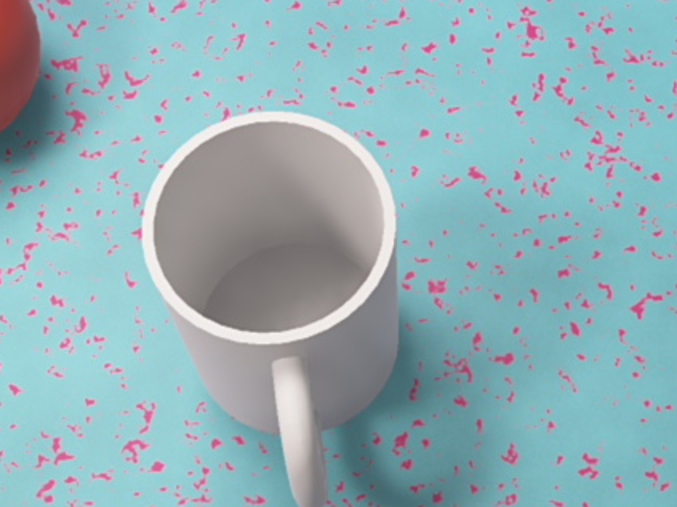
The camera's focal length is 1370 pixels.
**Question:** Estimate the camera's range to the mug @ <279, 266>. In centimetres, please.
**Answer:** I'd say 48.1 cm.

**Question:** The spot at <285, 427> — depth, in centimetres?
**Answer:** Around 38 cm.

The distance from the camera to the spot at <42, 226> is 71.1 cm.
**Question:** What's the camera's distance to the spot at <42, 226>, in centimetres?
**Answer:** From what you told me, 71.1 cm.

